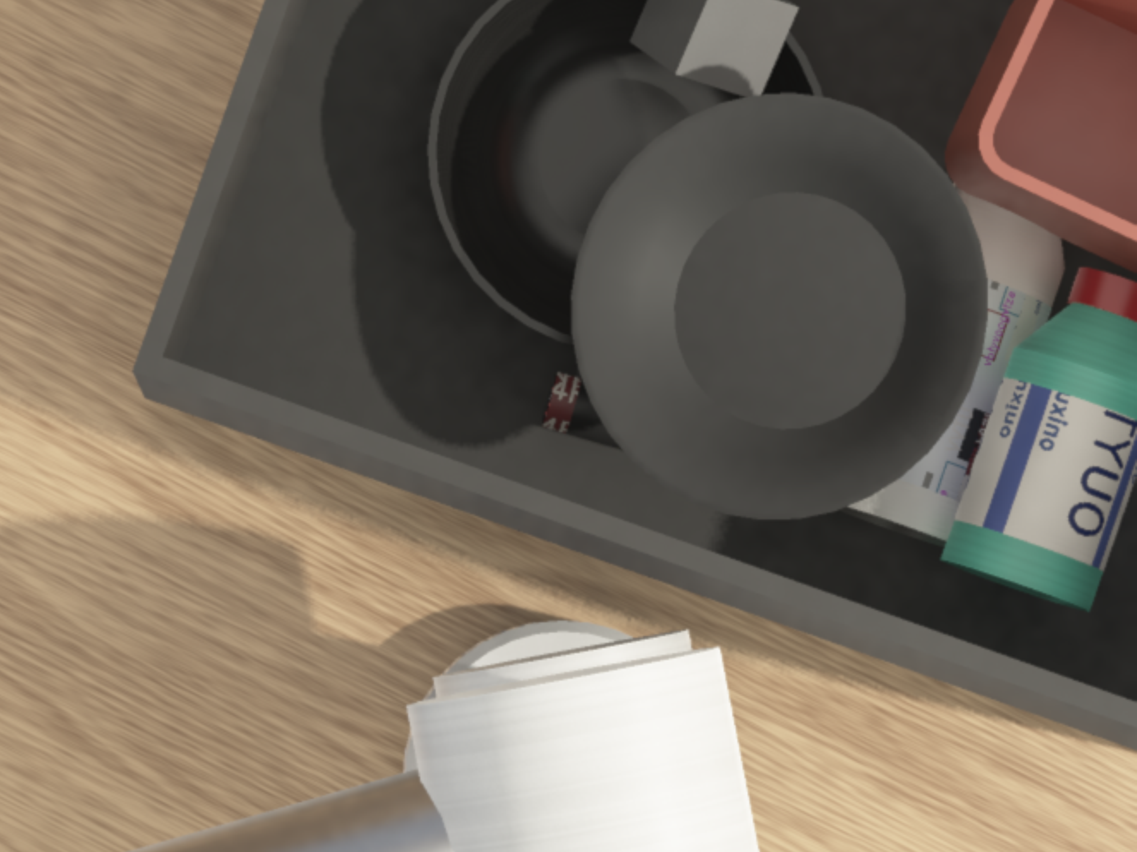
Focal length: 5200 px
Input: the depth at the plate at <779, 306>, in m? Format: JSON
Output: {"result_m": 1.84}
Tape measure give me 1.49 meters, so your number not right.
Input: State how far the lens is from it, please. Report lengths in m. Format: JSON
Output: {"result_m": 1.49}
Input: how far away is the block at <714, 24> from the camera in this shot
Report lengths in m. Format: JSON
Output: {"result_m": 1.51}
